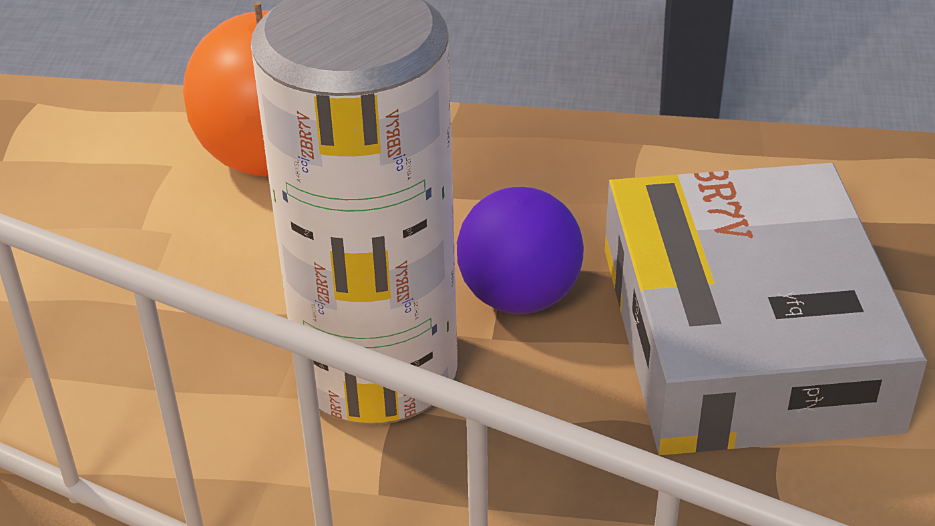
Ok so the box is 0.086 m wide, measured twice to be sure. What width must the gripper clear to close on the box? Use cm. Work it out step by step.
True span ≈ 8.6 cm (given)
There's nothing to calculate: the width is 8.6 cm.
